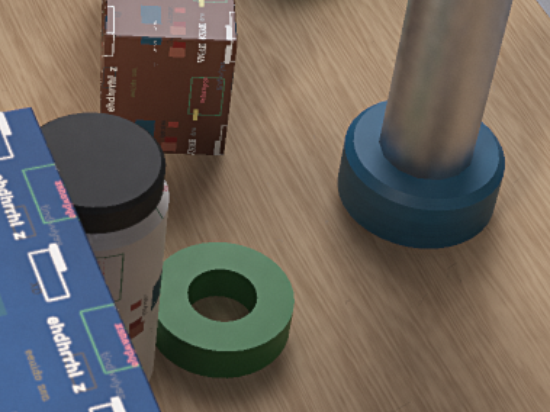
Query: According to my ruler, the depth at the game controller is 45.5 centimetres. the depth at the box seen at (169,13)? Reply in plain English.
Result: It's roughly 84.1 centimetres from the lens.
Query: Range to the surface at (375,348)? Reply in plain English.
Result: Depth: 80.8 centimetres.
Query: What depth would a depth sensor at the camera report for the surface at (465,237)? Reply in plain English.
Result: The surface at (465,237) sits about 85.4 centimetres away.
